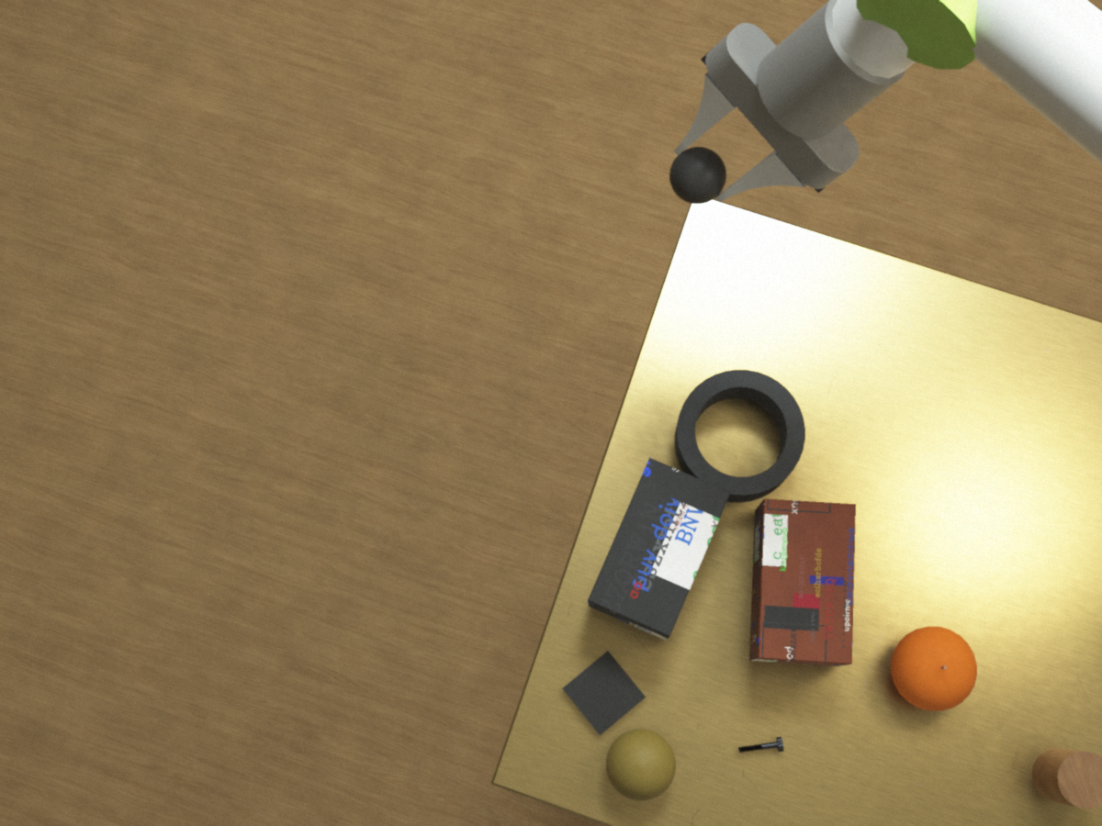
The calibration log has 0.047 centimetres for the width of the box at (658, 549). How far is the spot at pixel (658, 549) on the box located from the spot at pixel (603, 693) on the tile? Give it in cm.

13.9 centimetres

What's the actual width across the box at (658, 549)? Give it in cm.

0.047 centimetres can't be right. It looks like about 7.1 centimetres.

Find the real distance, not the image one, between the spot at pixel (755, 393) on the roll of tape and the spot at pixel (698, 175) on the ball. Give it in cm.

28.1 centimetres

